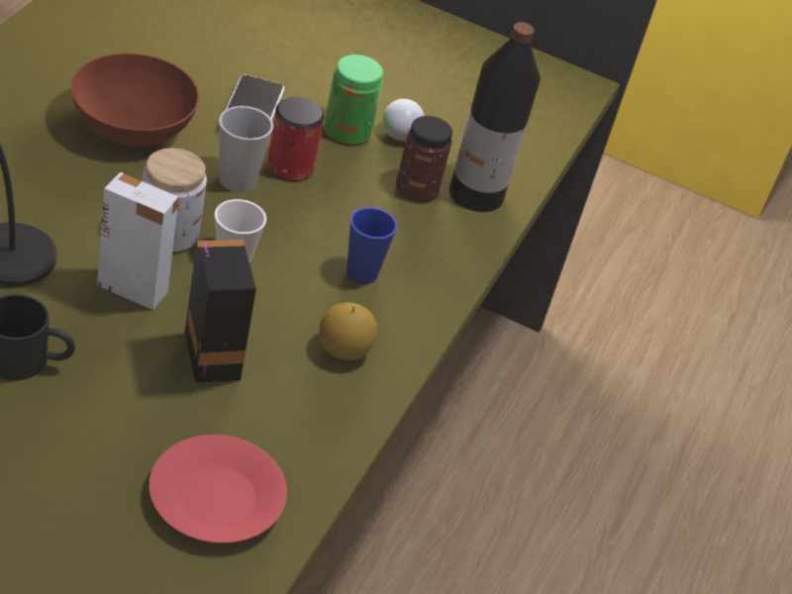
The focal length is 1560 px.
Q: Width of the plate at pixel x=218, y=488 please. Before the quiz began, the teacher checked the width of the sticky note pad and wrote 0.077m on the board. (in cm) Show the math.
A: Depth: about 190.0 cm
Endpoints: (149, 488), (285, 488)
Size in the image = 285 - 149 = 136 px
Actual size = depth * size in the image / focal length = 190.0 * 136 / 1560 = 16.6 cm
